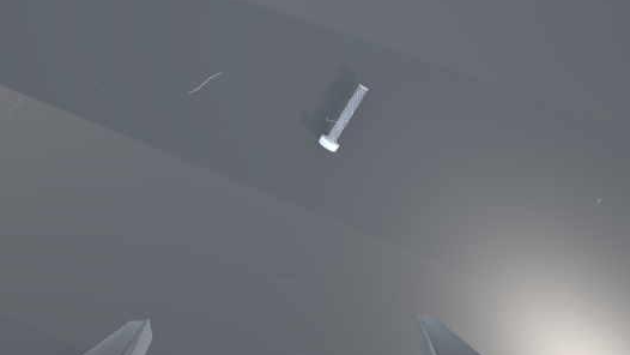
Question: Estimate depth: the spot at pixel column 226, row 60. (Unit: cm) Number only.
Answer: 24.8

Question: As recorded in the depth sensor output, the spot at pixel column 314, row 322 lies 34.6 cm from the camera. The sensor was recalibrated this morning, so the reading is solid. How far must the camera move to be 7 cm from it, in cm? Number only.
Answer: 27.6

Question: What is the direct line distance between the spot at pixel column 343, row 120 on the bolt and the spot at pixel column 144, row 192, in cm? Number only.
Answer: 13.4

